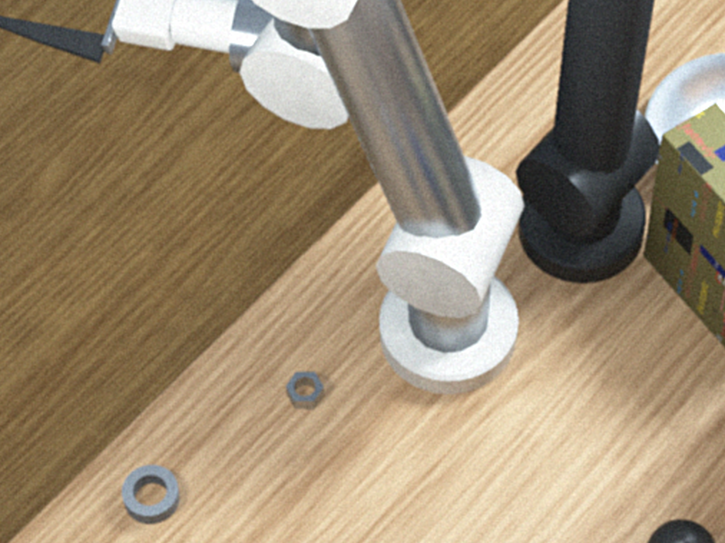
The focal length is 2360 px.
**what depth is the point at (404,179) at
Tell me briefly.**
Seen from the camera, the point at (404,179) lies at a depth of 6.7 feet.

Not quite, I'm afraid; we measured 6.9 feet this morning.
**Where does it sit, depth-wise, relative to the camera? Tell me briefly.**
Along the camera's viewing axis, the point at (404,179) is 6.9 feet out.

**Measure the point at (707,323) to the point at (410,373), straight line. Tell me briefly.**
A string stretched from the point at (707,323) to the point at (410,373) would measure 1 foot.

